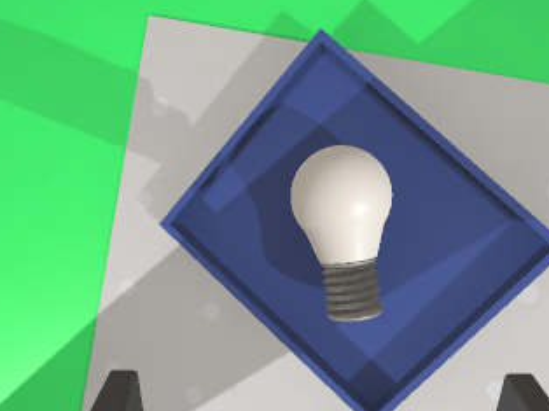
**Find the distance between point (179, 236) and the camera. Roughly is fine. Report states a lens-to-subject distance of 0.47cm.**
0.47cm can't be right. It looks like about 24cm.

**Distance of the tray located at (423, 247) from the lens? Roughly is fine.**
approx. 23cm

